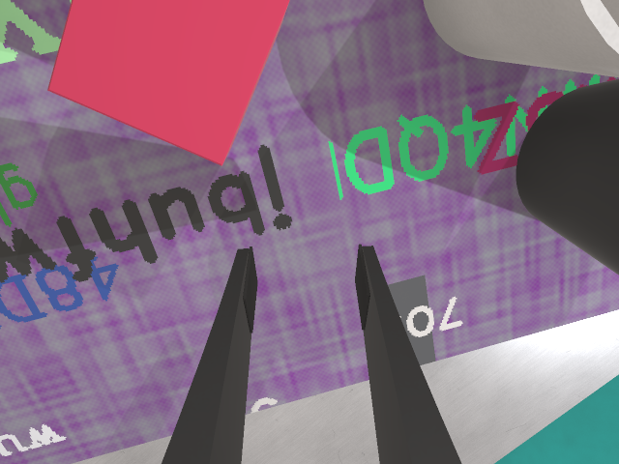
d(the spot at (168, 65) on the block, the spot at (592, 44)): 8.9 cm
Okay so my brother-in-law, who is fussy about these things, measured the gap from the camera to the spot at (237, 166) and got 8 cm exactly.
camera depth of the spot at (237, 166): 8 cm
